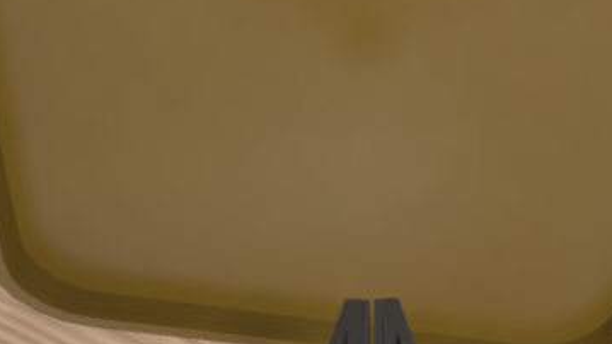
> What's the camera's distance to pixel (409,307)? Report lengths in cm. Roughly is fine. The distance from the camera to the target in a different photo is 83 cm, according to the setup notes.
24 cm
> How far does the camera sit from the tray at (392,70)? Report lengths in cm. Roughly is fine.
16 cm
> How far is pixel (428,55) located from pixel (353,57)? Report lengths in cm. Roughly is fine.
2 cm
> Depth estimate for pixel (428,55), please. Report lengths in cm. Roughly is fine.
16 cm
